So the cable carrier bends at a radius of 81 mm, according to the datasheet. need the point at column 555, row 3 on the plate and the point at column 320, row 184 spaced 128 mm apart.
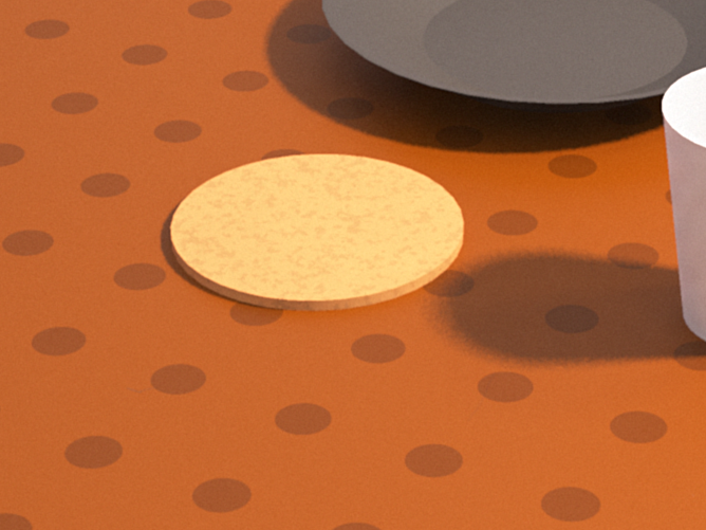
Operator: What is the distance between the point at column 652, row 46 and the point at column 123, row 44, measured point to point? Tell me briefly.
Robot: Around 211 mm.
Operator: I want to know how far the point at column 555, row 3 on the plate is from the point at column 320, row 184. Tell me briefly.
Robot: They're about 176 mm apart.
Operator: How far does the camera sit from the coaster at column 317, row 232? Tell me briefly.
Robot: It's 977 mm away.
